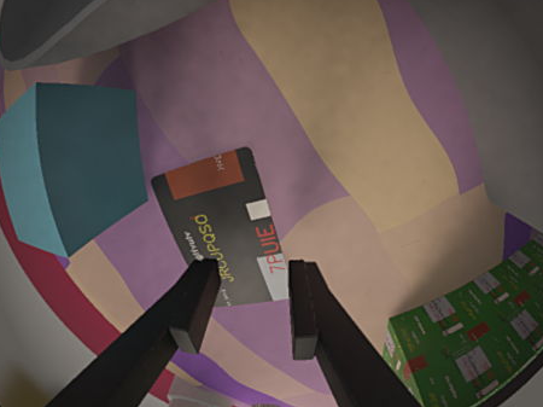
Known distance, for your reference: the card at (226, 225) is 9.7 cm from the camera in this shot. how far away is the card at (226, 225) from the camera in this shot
9.7 cm
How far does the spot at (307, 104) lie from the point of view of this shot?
about 7.8 cm
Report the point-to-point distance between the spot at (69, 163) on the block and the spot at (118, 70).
about 6 cm
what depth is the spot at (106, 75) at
about 7.4 cm
